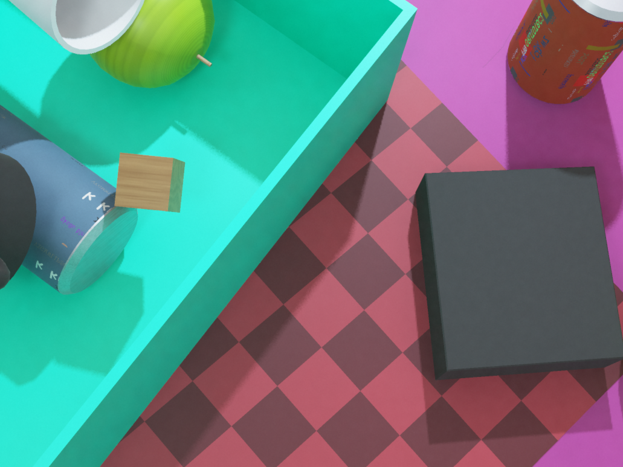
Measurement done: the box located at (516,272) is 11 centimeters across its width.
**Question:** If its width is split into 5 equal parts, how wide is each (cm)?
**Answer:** 2.2 centimeters

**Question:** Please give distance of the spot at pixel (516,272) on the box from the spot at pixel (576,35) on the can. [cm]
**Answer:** 14.1 centimeters

